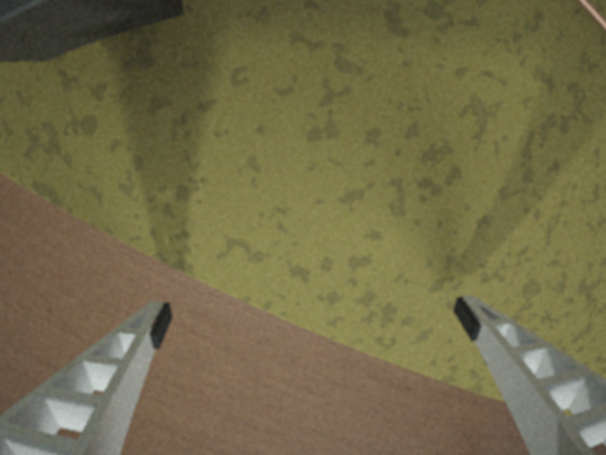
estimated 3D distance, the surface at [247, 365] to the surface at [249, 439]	13.5 in
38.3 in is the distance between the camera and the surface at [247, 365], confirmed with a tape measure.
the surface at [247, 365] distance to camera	38.3 in
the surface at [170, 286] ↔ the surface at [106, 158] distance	32.5 in
